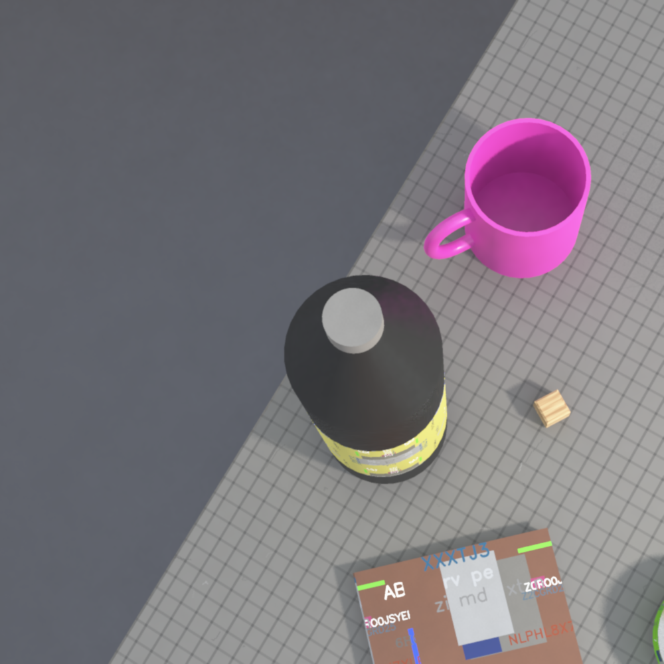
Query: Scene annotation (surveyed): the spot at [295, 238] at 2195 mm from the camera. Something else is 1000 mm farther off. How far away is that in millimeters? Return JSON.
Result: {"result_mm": 3195}
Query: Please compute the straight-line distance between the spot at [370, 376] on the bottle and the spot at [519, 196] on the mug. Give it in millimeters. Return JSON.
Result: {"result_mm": 387}
